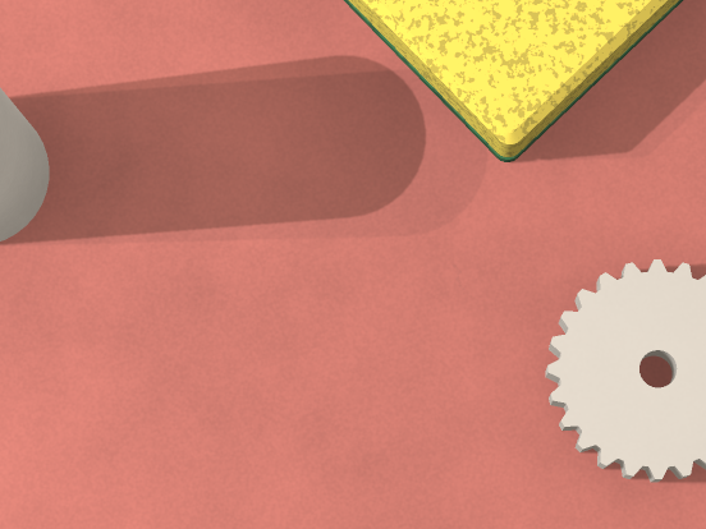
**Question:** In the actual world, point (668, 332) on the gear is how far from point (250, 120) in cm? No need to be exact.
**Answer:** 9 cm

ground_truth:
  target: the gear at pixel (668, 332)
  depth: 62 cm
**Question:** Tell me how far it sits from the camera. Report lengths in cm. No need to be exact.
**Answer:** 62 cm

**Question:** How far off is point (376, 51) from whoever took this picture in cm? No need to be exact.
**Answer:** 64 cm

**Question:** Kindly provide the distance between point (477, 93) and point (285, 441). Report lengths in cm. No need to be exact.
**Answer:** 8 cm

